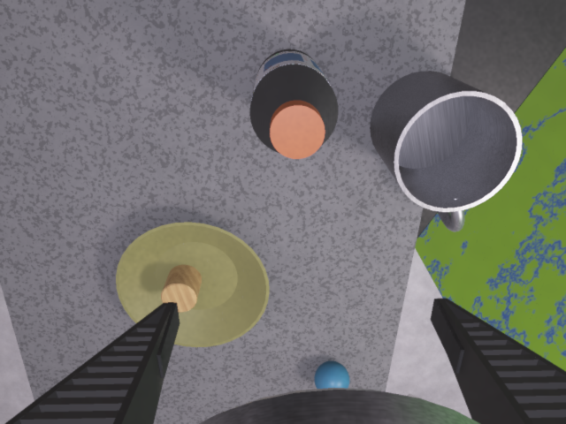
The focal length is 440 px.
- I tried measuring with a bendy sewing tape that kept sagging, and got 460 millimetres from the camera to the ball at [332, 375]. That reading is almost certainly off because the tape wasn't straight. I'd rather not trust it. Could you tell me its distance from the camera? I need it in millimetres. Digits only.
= 479
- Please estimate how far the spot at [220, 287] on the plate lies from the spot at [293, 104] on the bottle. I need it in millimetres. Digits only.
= 269
